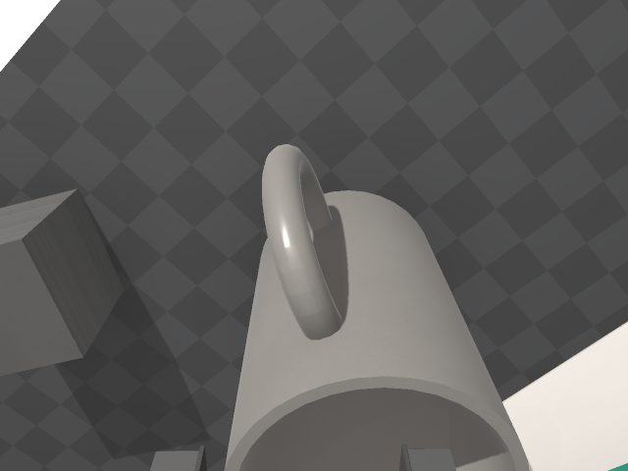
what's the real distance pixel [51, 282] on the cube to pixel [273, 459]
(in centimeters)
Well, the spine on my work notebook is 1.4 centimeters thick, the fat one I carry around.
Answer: Taking depth into account, pixel [51, 282] on the cube and pixel [273, 459] are 9.3 cm apart.
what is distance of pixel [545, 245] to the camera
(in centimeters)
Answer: Relative to the camera, pixel [545, 245] sits at a depth of 22.8 cm.
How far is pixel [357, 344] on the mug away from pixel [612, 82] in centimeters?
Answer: A straight line from pixel [357, 344] on the mug to pixel [612, 82] would be 14.7 cm long.
